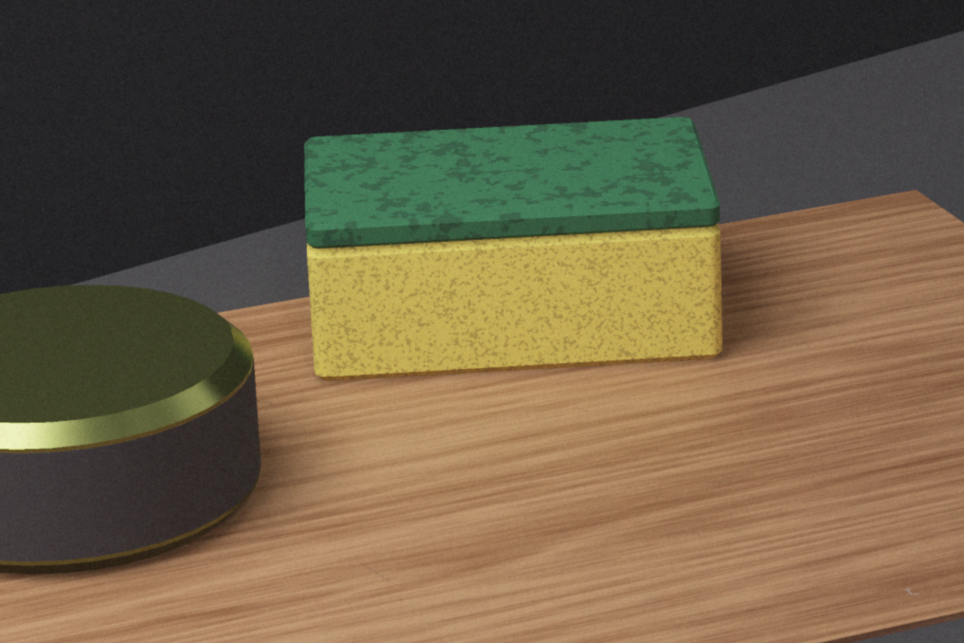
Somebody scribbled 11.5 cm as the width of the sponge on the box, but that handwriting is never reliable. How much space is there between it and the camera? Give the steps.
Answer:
Physical size ≈ 9.7 cm
Edges: (307, 259), (719, 236)
Apparent size = √((719 − 307)² + (259 − 236)²) = 413 px
Focal length ≈ 3630 px
Distance from the camera = focal length × physical size ÷ apparent size = 3630 × 9.7 ÷ 413 = 85.3 cm
